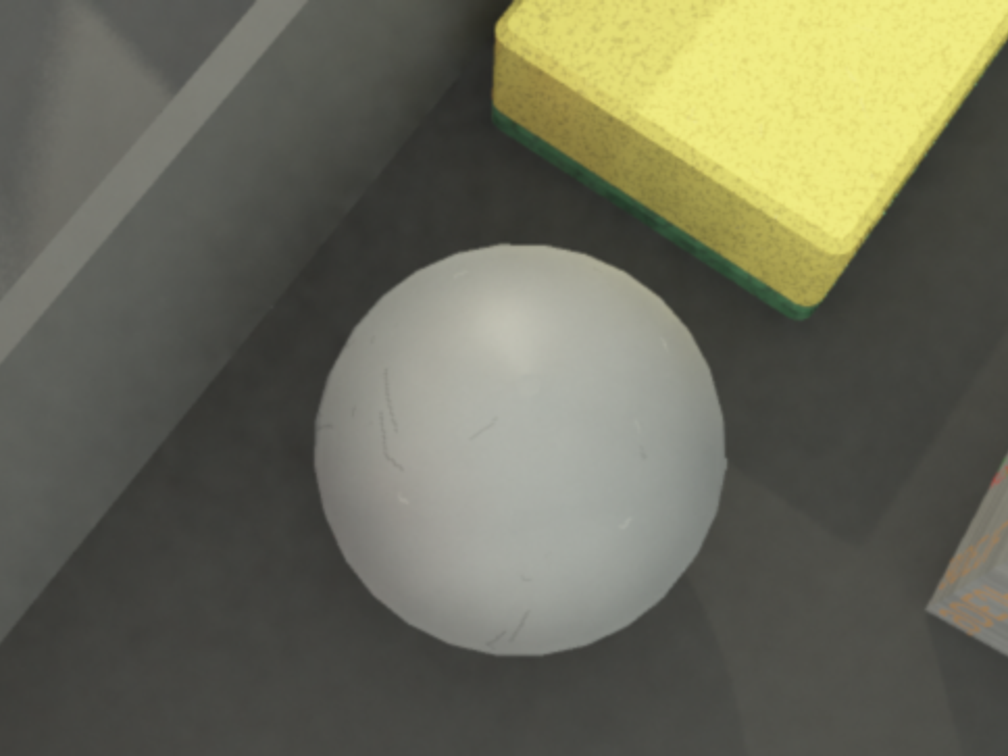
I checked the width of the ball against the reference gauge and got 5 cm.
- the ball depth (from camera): 17.3 cm.
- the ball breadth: 5 cm.
